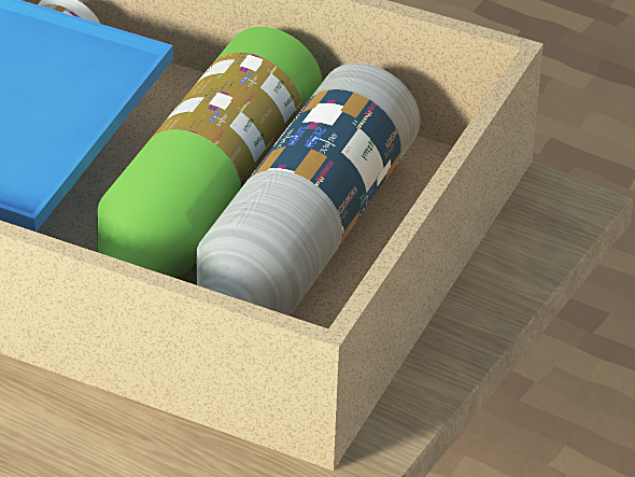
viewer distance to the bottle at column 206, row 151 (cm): 215
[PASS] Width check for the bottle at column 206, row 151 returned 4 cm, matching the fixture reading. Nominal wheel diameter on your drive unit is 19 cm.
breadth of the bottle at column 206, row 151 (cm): 4
